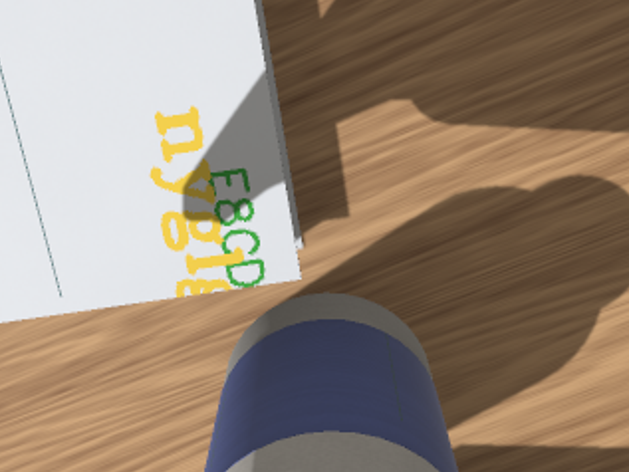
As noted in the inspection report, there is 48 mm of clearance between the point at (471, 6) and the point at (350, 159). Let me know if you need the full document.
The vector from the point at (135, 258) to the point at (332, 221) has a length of 54 mm.
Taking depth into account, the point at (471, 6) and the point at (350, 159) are 48 mm apart.
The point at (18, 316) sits 220 mm from the camera.
